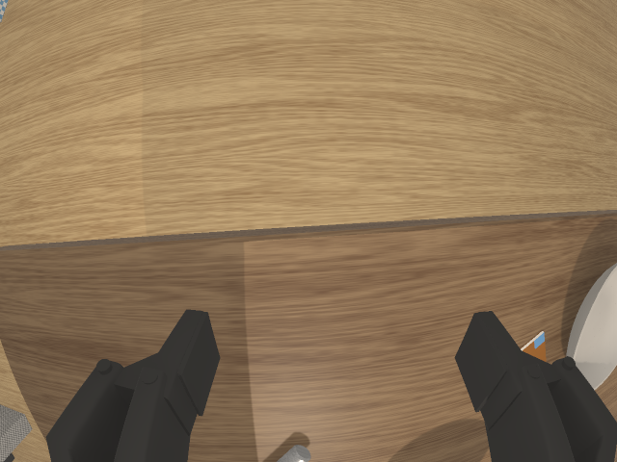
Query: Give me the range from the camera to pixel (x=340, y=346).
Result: 138 mm
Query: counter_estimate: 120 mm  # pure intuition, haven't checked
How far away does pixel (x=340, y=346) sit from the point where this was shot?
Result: 138 mm
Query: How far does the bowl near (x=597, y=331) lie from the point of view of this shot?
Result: 156 mm
